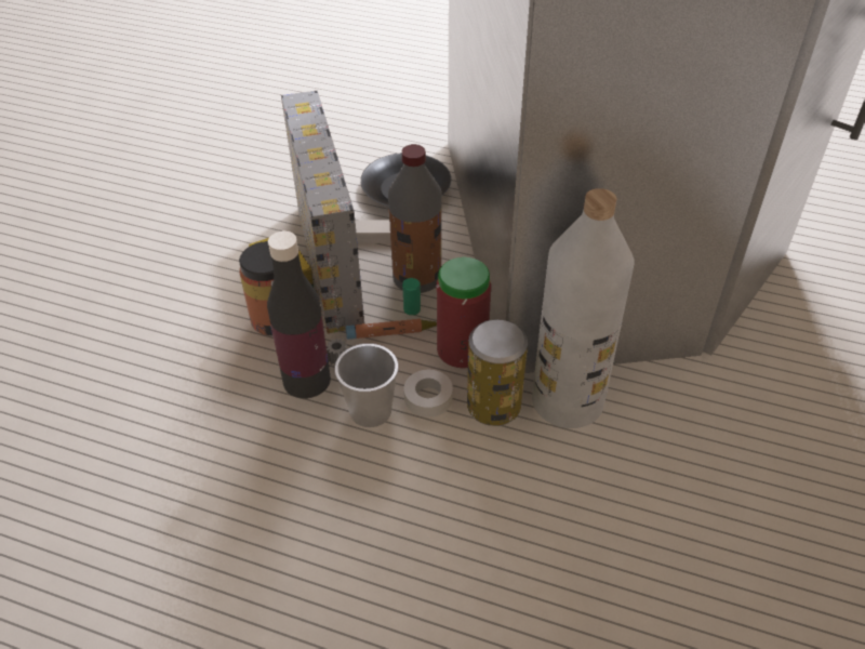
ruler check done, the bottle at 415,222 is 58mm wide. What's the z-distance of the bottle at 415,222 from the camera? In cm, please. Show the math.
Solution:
Real size = 5.8 cm (as stated)
Opposite edges: (389, 218), (441, 218)
Apparent size = 441 - 389 = 52 px
Focal length ≈ 870 px
Depth = focal length · real size / apparent size = 870 · 5.8 / 52 = 97.0 cm
